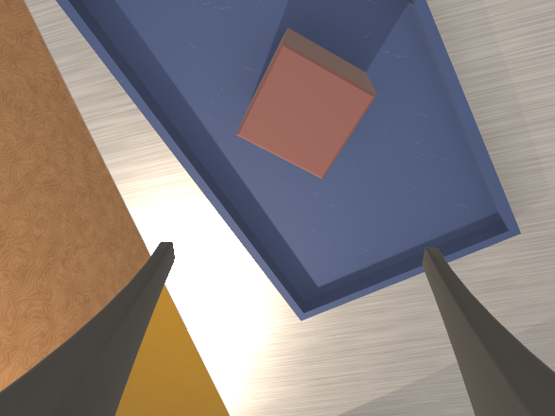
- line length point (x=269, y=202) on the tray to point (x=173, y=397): 146 cm
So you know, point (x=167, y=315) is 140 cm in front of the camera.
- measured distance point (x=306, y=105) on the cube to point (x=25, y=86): 75 cm
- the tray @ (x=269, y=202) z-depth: 33 cm
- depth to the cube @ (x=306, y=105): 23 cm
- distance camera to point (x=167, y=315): 140 cm
